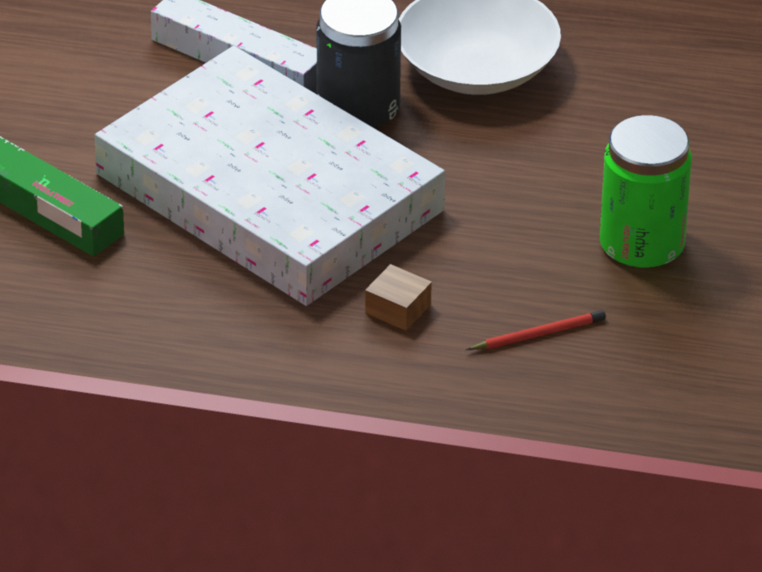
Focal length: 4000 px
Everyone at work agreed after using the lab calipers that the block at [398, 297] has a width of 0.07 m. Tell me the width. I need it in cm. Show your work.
Actual size: about 7.0 cm, as given
So the width is 7.0 cm.
